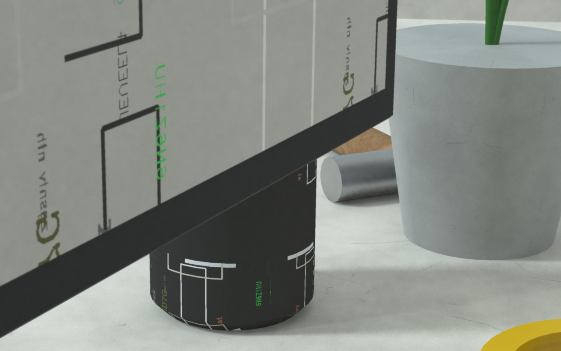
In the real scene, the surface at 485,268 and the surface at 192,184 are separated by 37.6 cm, point to point.
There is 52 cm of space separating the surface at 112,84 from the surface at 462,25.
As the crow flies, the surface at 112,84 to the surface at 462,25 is 52 cm.
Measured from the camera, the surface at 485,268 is 72.8 cm away.
